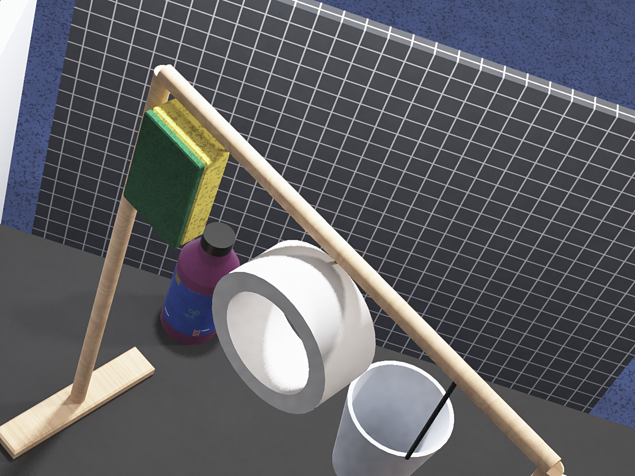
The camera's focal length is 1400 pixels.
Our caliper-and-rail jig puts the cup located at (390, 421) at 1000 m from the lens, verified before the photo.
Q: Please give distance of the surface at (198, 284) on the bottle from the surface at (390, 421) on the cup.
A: 318 millimetres.
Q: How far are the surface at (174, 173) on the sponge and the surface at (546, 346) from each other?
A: 957 millimetres.
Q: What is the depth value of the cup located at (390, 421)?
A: I think there's been a mix-up: it looks like 1021 millimetres, not 1000 m.
